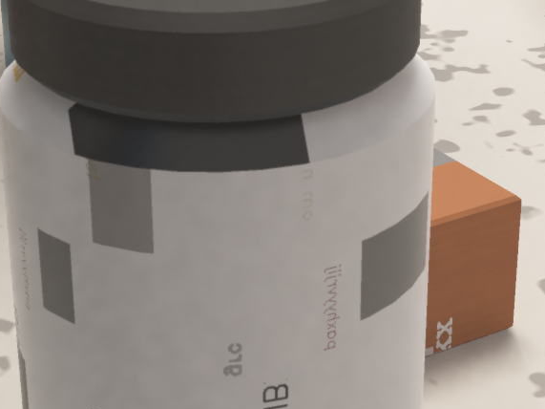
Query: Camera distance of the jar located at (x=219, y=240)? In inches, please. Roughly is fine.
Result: 8
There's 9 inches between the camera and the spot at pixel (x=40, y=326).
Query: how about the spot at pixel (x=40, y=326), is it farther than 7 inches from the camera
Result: yes
